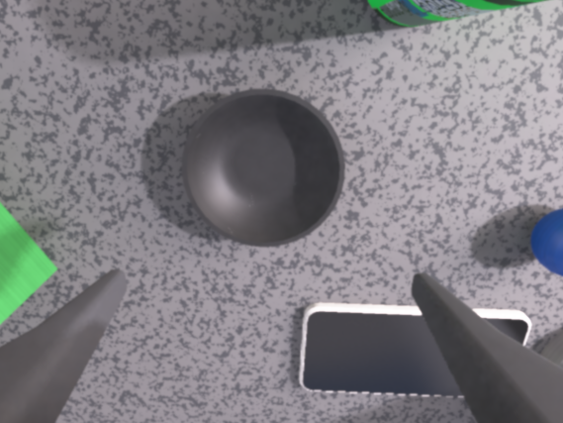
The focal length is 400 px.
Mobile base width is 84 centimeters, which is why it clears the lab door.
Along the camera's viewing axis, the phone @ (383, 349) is 28.9 centimeters out.
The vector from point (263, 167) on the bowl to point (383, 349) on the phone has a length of 15.9 centimeters.
